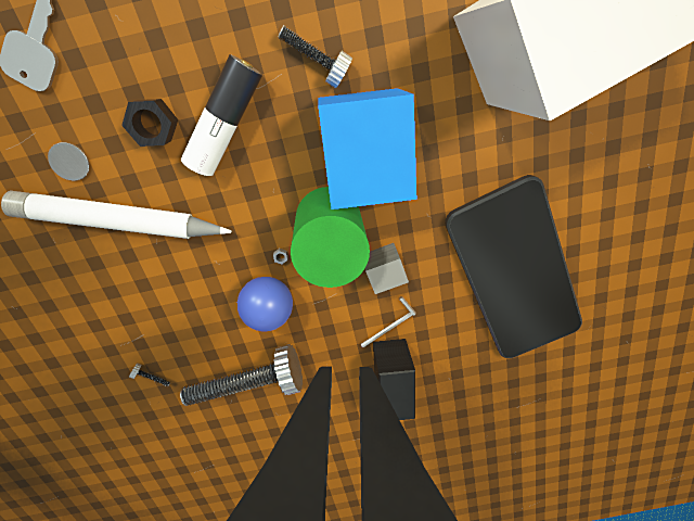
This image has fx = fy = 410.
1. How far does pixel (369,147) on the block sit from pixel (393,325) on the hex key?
162 mm.
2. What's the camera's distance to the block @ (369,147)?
224 mm.
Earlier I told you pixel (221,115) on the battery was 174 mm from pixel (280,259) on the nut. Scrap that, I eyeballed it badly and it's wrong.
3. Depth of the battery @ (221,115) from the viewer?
239 mm.
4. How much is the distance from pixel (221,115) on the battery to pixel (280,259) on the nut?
109 mm.
